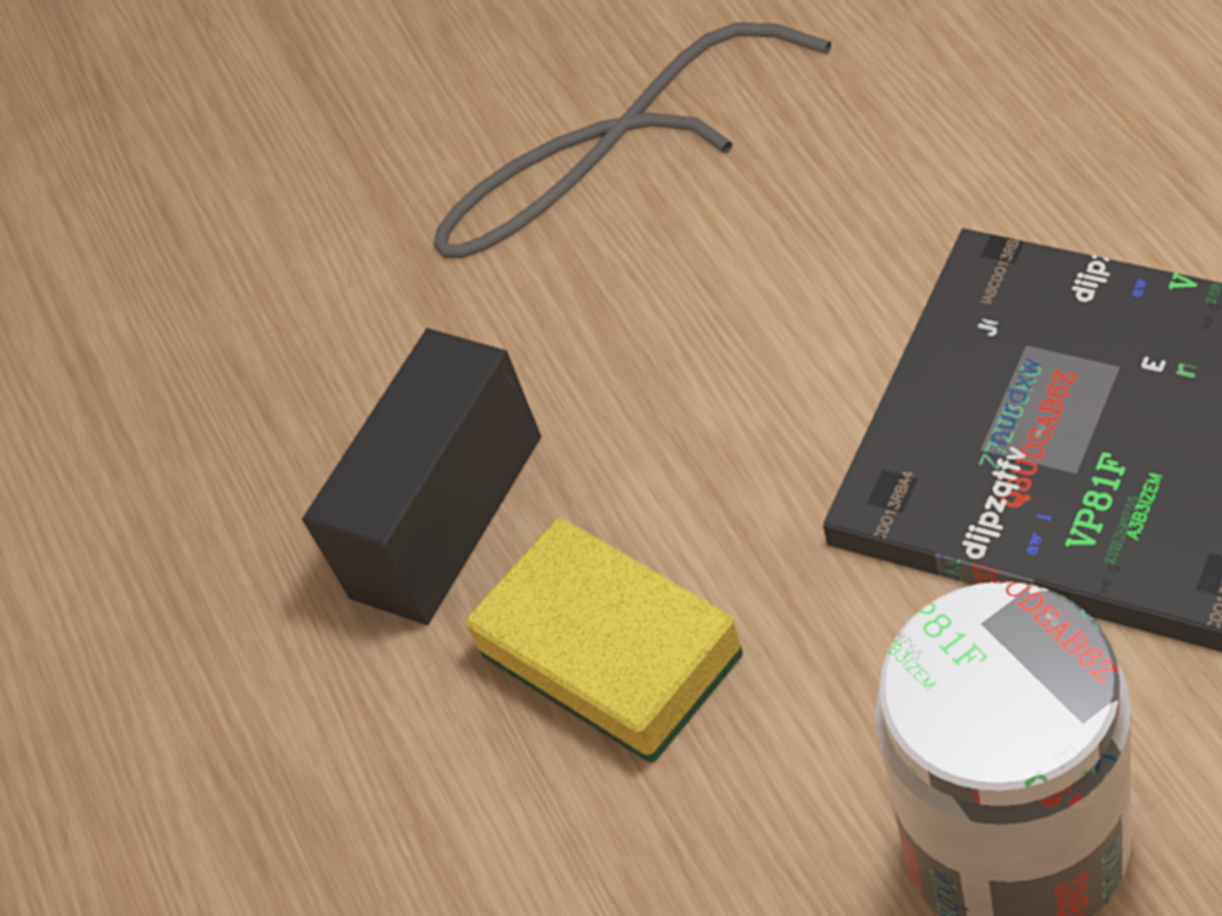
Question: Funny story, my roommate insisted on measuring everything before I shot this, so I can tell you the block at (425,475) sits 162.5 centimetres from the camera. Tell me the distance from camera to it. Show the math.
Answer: Distance = 162.5 cm (your figure)
No estimate is needed, so the answer is 162.5 cm.
